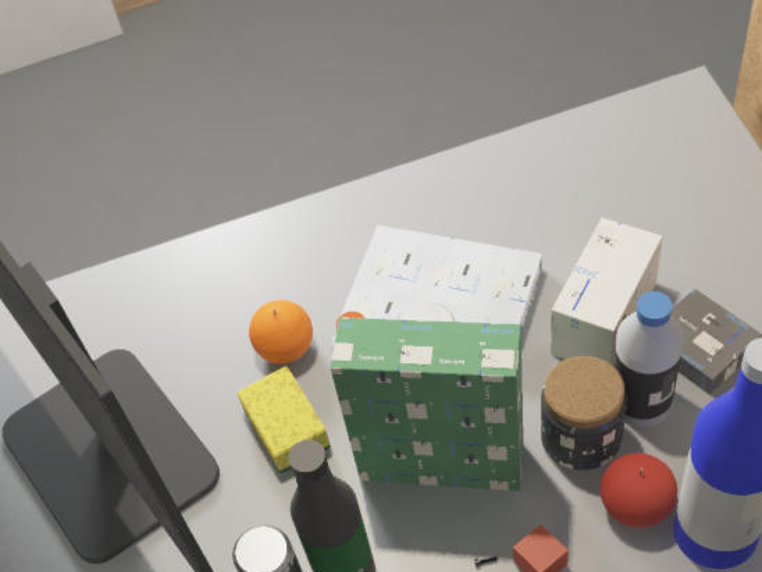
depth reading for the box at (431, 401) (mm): 1077
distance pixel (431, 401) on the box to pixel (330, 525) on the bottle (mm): 143
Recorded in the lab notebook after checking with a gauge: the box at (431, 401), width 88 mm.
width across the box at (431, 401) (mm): 88
